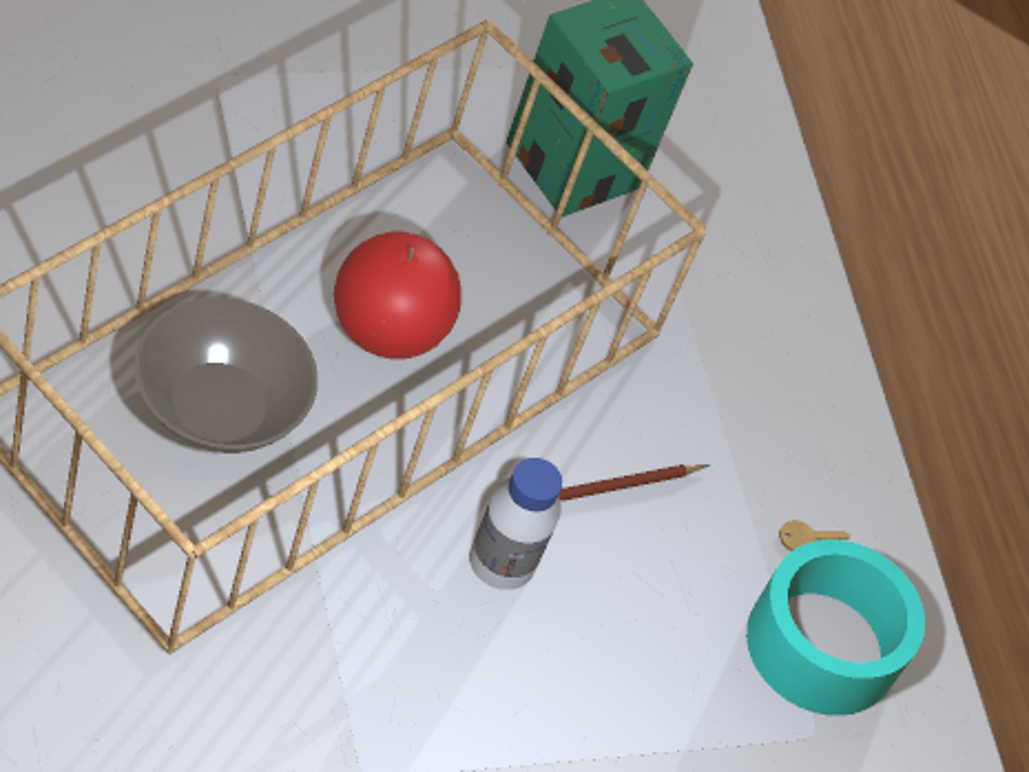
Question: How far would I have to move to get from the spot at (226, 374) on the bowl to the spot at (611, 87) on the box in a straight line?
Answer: 0.31 m

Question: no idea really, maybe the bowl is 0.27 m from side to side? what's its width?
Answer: 0.11 m

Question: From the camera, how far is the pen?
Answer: 1.63 m

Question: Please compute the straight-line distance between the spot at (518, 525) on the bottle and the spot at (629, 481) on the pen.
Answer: 0.14 m

